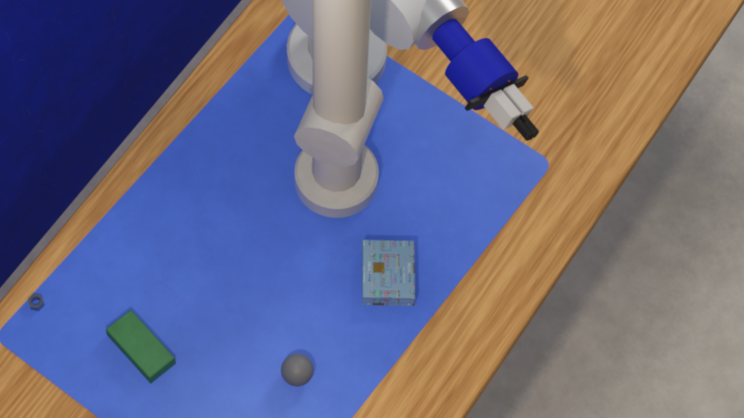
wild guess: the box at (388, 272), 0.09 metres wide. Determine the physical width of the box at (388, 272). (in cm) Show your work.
Distance from the camera ≈ 231.4 cm
Opposite edges: (362, 272), (414, 272)
Size in pixels = 414 − 362 = 52 px
Focal length ≈ 1720 px
True size = distance from the camera × size in pixels ÷ focal length = 231.4 × 52 ÷ 1720 = 7.0 cm
